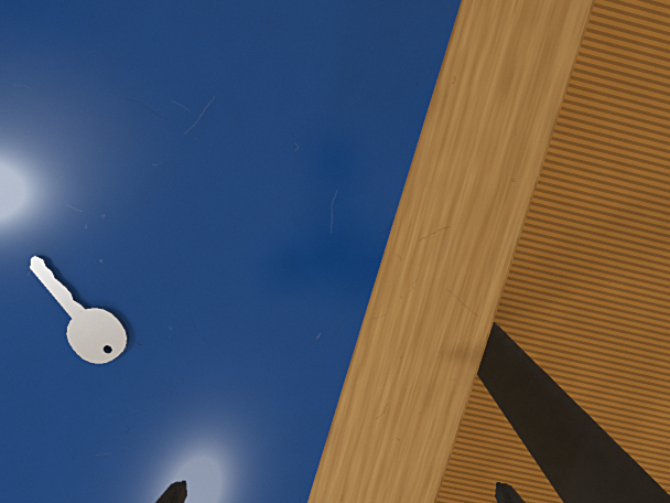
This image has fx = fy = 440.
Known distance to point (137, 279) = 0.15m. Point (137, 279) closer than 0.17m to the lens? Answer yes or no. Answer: Yes.
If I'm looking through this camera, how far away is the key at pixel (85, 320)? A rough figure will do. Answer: About 0.15m.
